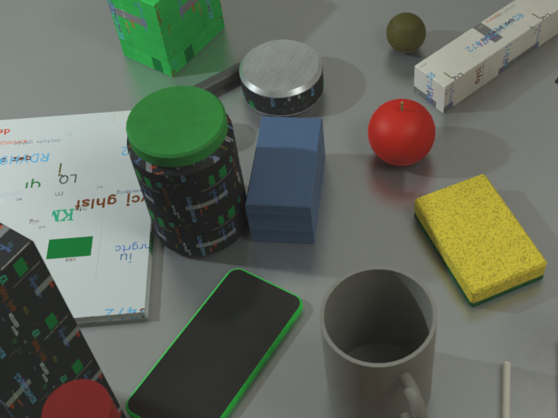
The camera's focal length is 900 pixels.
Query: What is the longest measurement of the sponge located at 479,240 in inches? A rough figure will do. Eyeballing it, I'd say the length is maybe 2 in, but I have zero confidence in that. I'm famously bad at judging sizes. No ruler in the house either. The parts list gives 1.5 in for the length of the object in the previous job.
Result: 5 in
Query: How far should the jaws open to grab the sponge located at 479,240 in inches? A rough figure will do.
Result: 3 in
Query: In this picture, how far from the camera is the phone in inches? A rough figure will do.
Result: 29 in
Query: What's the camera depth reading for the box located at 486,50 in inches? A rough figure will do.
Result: 36 in
